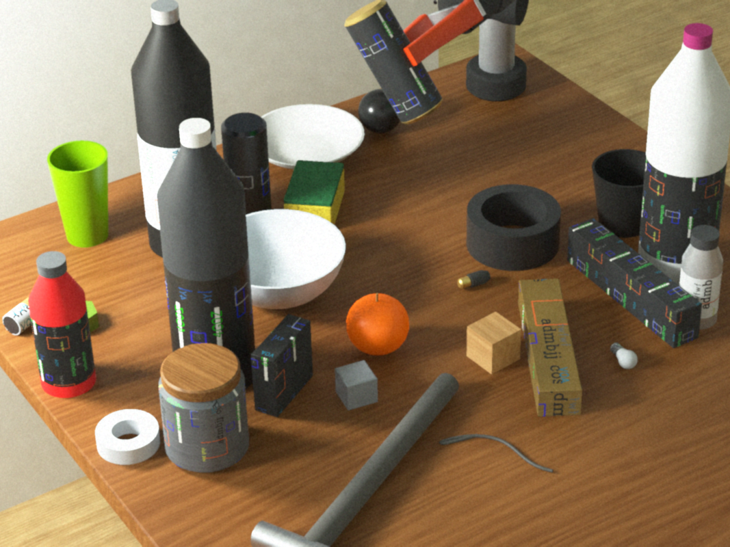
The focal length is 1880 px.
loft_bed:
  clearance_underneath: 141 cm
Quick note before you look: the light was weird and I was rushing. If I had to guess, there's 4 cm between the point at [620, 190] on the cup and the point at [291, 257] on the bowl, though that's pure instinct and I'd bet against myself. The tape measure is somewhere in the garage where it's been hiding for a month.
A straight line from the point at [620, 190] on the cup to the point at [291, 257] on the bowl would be 39 cm long.
